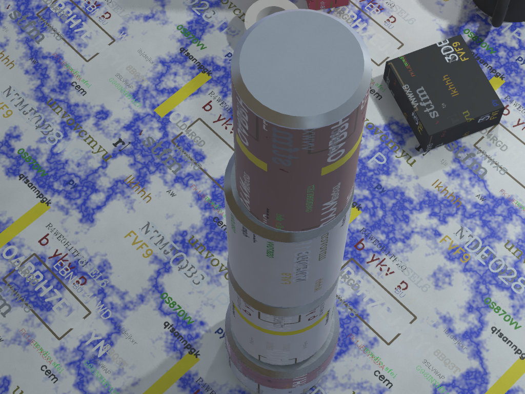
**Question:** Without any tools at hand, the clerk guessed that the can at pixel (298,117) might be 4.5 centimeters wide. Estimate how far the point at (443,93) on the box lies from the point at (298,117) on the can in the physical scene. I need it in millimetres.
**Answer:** 477

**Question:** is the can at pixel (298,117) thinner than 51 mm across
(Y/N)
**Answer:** N.

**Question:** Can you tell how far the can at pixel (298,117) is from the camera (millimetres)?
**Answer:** 503

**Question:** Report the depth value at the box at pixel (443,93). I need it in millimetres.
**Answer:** 956

